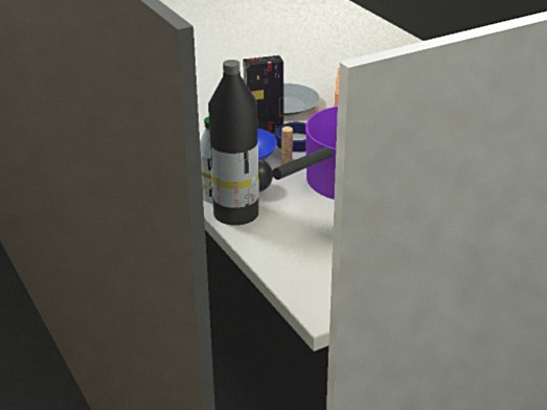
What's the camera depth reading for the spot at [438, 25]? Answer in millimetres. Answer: 2376mm
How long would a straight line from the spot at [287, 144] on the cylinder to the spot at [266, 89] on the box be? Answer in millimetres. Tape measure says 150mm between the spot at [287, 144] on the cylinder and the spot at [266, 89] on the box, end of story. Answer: 150mm
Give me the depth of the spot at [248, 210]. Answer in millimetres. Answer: 1679mm
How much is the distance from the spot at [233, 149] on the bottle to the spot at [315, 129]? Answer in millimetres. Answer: 288mm
